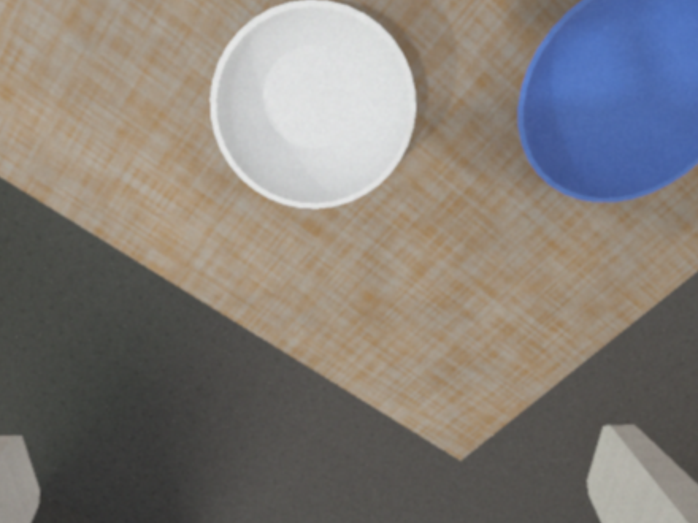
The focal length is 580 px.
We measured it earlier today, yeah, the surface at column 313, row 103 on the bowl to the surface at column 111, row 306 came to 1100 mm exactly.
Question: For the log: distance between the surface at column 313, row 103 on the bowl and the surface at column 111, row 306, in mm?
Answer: Straight line: 1100 mm.

